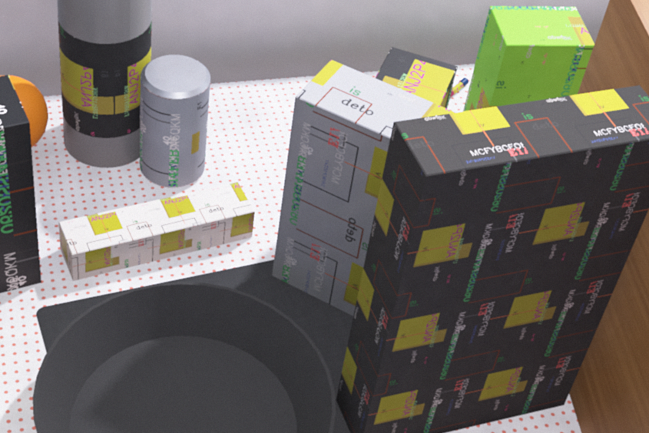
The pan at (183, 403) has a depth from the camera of 96.9 centimetres.
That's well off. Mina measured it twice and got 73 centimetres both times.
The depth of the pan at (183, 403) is 73 centimetres.
